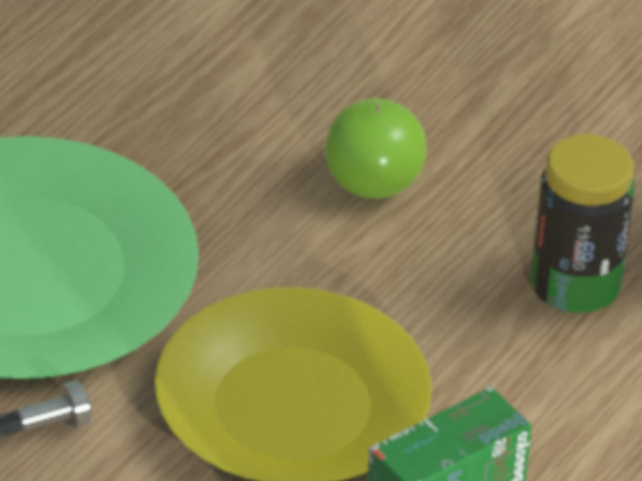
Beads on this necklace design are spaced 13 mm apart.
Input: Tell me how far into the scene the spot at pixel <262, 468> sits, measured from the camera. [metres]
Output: 2.48 meters
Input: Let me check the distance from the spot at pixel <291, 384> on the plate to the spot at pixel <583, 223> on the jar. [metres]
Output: 0.22 meters
